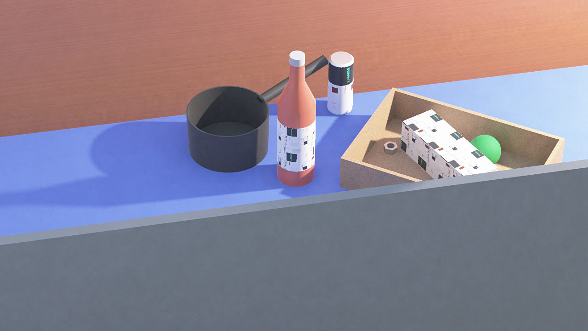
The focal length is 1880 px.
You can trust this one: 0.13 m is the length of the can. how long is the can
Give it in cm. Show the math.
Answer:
Real size = 13.0 cm, as given
So the length is 13.0 cm.
